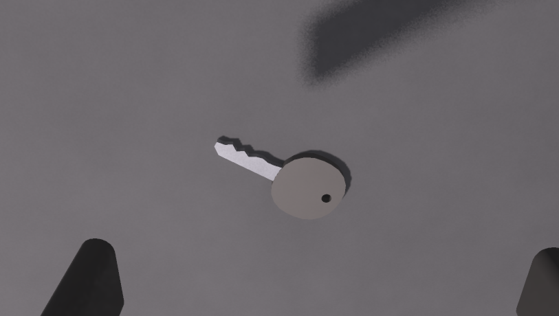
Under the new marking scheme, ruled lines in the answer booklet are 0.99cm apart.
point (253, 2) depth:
16cm
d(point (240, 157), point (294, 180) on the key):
2cm
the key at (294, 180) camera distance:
19cm
